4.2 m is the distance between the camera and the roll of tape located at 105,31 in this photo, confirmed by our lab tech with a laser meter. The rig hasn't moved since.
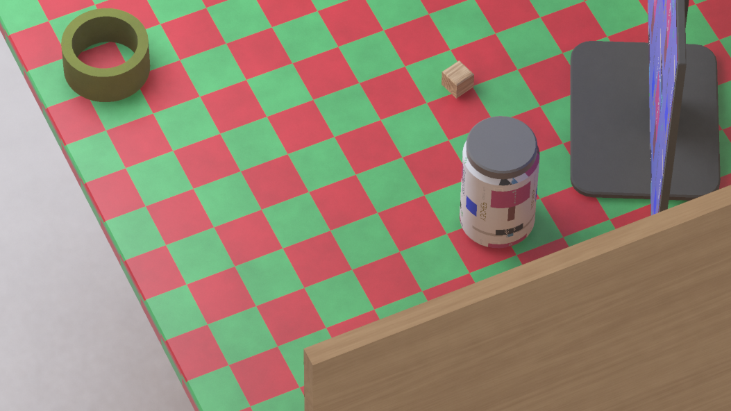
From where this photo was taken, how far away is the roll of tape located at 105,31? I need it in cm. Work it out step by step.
Distance from the camera = 420.0 cm (as stated)
There's nothing to calculate: the depth is 420.0 cm.
